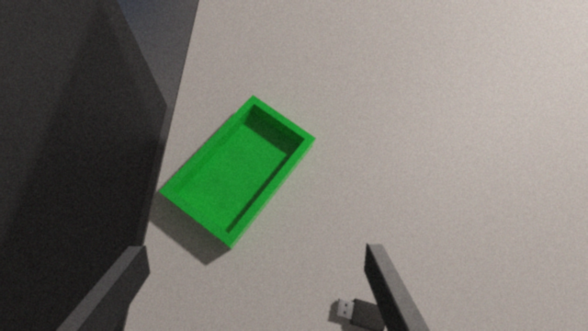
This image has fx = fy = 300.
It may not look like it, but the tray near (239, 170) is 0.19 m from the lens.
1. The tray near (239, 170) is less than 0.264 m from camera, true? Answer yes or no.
Yes.
